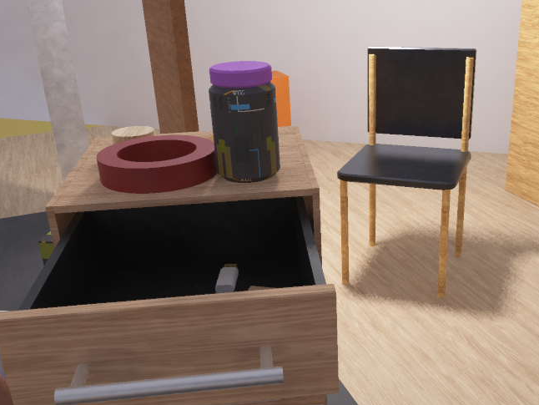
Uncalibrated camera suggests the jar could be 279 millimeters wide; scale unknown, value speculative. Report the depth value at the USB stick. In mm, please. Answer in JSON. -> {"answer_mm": 620}
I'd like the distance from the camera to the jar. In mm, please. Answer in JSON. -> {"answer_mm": 591}
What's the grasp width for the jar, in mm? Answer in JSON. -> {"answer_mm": 59}
